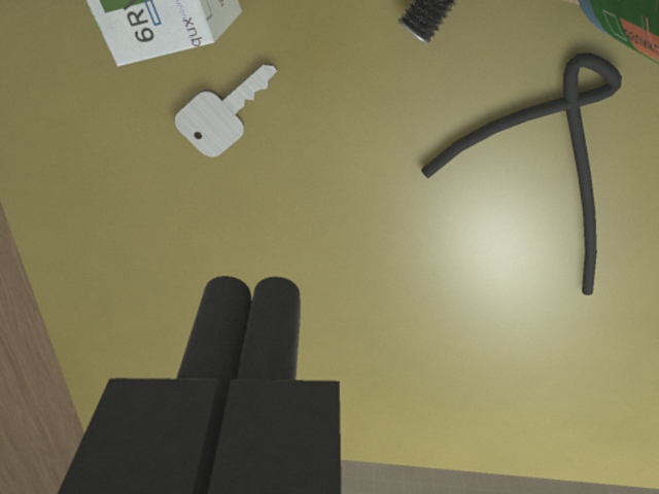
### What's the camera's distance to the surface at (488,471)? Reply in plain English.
Close to 40.2 cm.

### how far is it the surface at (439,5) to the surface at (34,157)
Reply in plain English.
Just about 20.5 cm.

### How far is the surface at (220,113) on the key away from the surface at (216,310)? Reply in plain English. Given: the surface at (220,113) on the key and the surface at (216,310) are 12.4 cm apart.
I get 12.4 cm.

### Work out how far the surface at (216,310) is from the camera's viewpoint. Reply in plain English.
The camera is 13 cm from the surface at (216,310).

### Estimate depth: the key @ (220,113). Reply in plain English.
22.3 cm.

